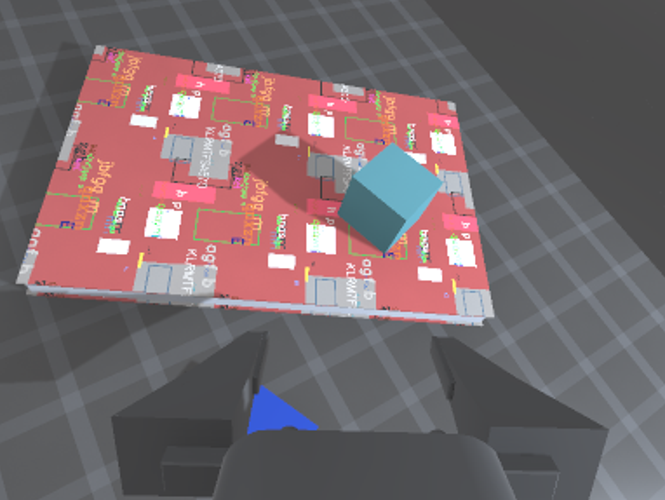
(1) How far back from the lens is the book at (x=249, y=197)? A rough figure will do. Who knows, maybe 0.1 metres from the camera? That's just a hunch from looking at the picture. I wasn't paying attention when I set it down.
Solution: 0.24 metres
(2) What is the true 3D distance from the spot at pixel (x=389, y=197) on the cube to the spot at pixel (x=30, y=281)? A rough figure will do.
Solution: 0.16 metres
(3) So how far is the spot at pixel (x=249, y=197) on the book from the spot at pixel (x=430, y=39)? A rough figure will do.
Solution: 0.21 metres
